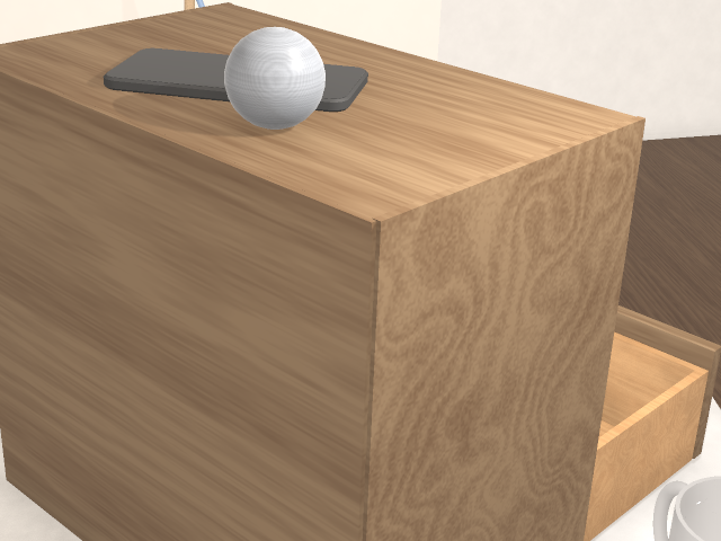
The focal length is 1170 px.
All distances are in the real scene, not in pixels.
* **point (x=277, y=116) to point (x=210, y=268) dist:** 93 millimeters
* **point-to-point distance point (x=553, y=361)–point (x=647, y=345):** 286 millimeters
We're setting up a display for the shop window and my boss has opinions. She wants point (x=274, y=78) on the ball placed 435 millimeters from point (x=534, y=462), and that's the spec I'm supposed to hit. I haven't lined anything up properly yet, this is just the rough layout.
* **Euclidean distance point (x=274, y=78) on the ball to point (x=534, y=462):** 303 millimeters
